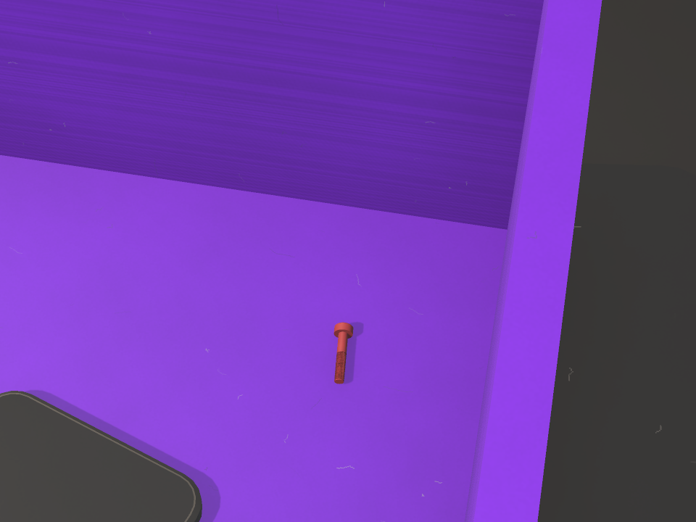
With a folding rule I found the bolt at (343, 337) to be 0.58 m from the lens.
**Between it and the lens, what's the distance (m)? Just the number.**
0.58

